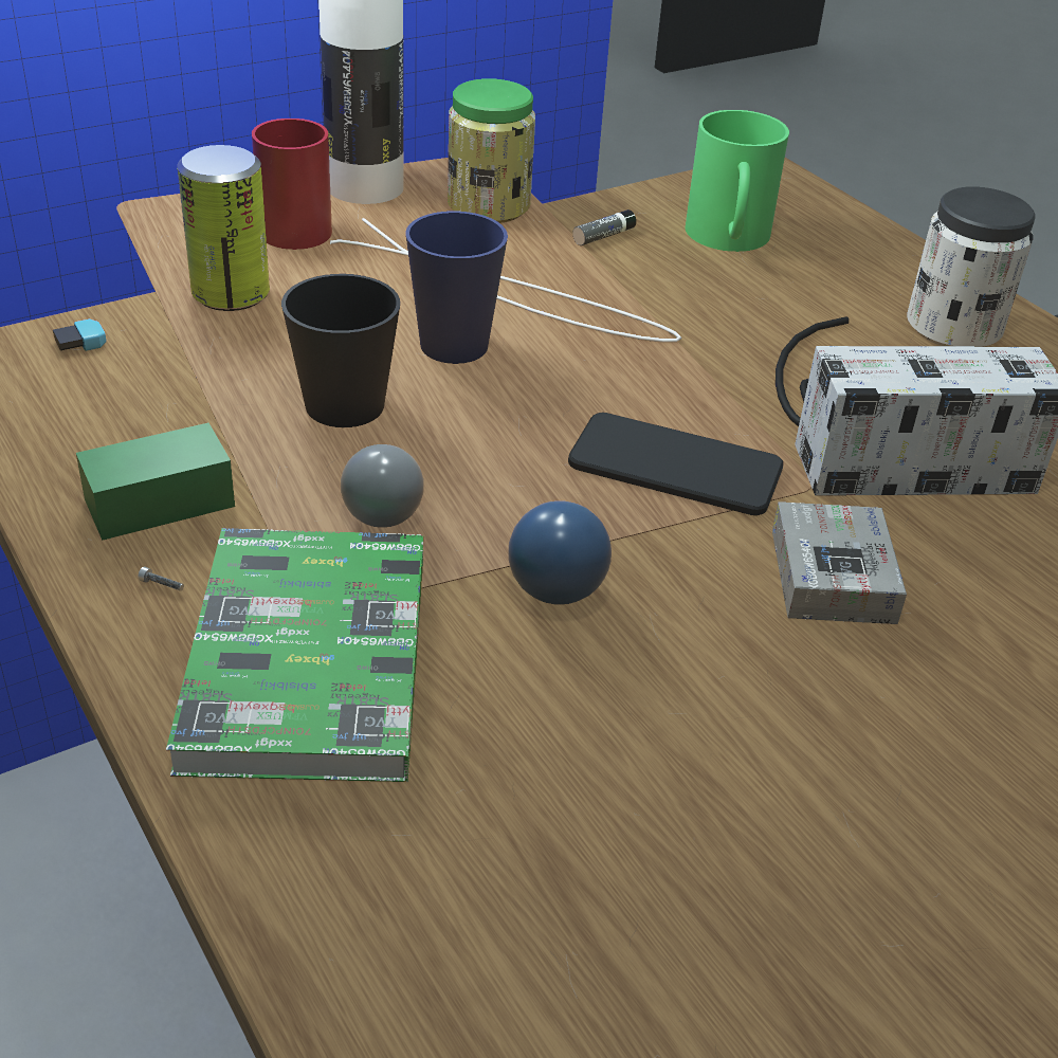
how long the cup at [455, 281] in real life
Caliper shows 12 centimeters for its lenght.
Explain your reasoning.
Real size ≈ 12.0 cm, as given
Answer: 12.0 cm
